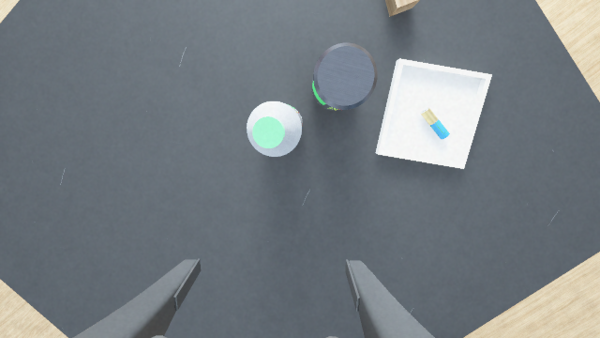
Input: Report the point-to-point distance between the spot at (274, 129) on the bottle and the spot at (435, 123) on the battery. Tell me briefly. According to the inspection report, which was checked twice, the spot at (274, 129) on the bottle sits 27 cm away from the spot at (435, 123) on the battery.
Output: I'll go with the given 27 cm.
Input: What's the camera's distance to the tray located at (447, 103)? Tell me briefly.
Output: 41.7 cm from the camera.
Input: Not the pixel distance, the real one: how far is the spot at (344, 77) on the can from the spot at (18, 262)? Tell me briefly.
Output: I get 65.9 cm.
